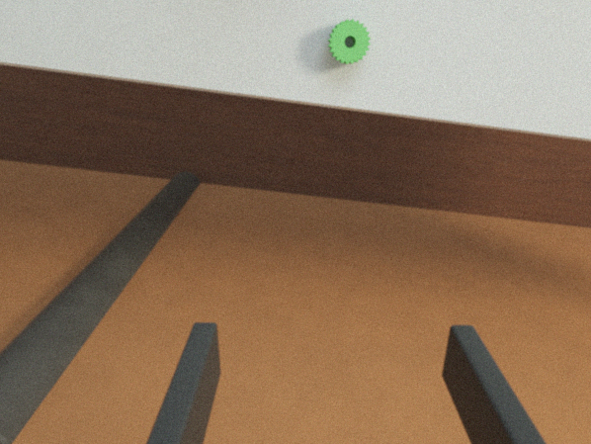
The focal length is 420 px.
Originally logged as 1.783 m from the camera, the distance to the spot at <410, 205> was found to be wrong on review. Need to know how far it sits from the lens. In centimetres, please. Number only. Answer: 131.3
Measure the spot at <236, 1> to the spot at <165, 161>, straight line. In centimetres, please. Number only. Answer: 102.5
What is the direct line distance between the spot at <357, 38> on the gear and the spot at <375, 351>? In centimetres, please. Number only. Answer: 45.6
